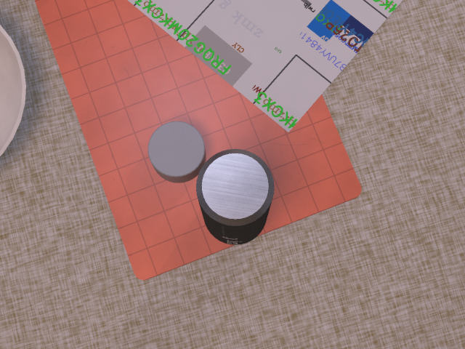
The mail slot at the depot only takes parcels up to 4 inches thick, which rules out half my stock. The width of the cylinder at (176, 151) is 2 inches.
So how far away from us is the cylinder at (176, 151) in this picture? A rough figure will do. 29 inches
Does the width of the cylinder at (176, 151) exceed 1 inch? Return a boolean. True
